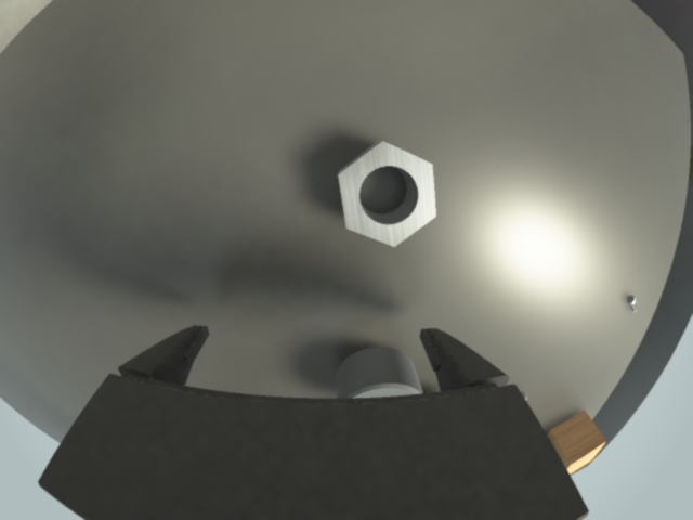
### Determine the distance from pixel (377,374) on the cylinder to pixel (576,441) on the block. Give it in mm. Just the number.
260

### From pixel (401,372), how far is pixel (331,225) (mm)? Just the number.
73

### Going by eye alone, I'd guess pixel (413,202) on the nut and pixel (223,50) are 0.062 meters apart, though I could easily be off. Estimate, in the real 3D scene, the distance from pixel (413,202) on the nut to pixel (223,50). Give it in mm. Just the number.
99

